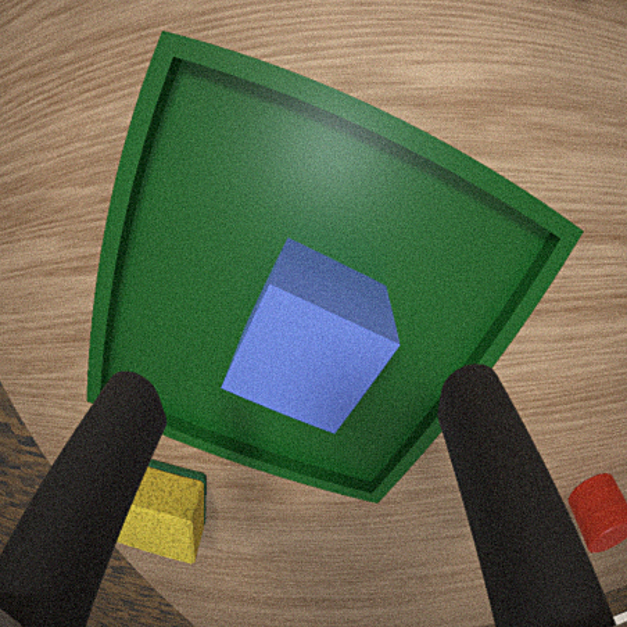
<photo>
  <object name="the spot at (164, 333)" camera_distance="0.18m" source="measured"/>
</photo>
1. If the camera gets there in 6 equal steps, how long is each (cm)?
3 cm
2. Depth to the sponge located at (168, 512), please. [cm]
20 cm
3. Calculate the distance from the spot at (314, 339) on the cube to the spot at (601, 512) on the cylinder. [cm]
24.5 cm
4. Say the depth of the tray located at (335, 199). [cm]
14.6 cm
